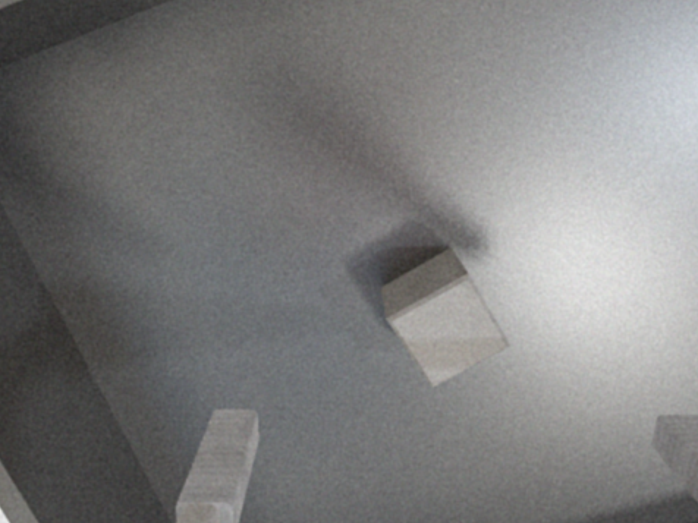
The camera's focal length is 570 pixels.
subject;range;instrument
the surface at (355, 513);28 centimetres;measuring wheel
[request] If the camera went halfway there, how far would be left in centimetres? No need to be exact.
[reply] 14
